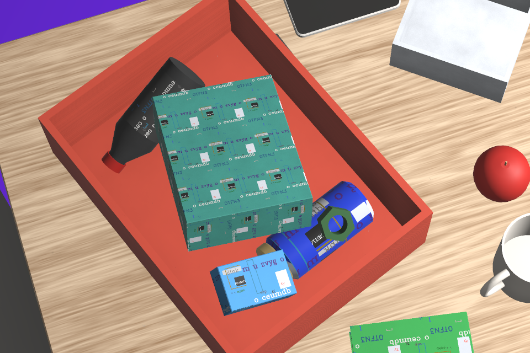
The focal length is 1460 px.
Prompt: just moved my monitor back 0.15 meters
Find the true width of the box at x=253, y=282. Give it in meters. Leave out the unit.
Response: 0.06

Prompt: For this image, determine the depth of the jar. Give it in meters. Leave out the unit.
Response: 1.81

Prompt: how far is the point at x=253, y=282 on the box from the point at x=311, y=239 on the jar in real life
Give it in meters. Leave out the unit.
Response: 0.1

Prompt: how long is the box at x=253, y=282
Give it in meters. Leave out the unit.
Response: 0.09

